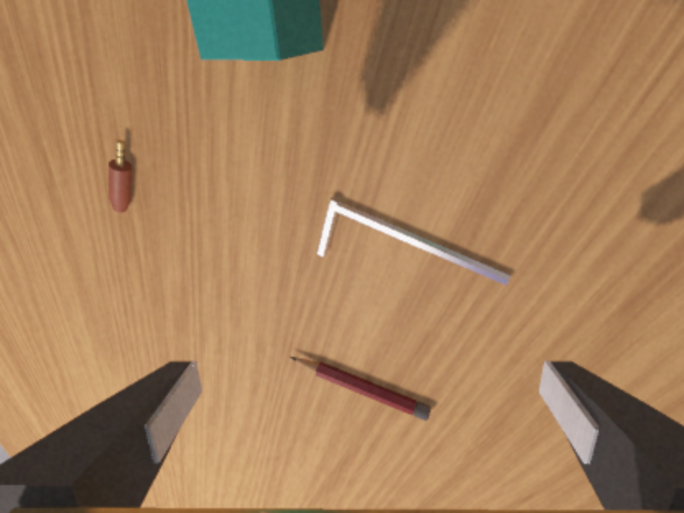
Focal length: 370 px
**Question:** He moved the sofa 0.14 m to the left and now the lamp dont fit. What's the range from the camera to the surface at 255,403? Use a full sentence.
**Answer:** The camera depth at the surface at 255,403 is 0.282 m.

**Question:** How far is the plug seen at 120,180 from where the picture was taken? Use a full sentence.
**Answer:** The z-distance from the camera to the plug seen at 120,180 is 0.19 m.

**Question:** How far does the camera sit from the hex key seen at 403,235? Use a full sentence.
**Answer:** The hex key seen at 403,235 is at a depth of 0.15 m.

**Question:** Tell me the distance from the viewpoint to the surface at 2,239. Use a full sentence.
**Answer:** The surface at 2,239 has a depth from the camera of 0.288 m.

